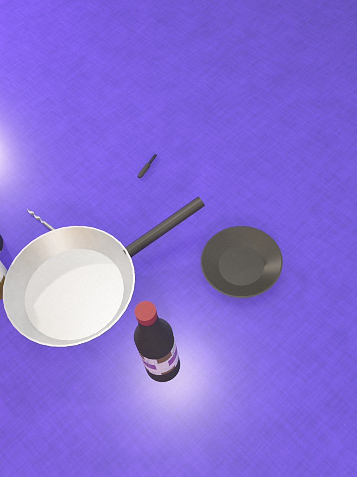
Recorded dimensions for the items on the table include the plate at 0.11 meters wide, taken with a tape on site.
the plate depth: 0.81 meters.
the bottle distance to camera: 0.638 meters.
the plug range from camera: 0.902 meters.
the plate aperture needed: 0.11 meters.
